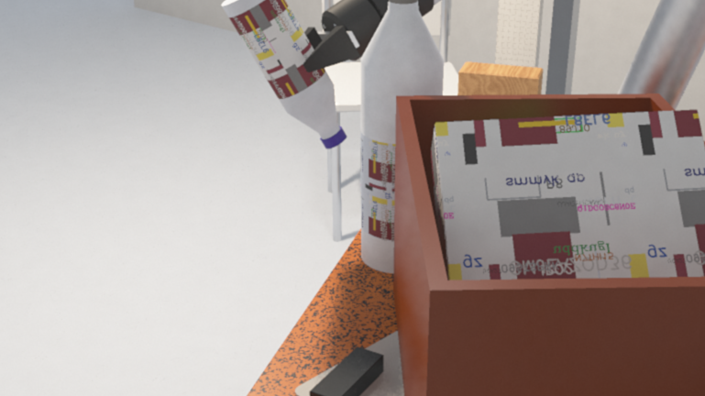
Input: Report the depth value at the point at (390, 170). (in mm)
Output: 1014
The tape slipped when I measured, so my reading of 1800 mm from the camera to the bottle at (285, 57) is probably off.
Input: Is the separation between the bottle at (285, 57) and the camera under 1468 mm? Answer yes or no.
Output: yes
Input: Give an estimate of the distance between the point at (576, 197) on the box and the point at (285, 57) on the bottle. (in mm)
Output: 469
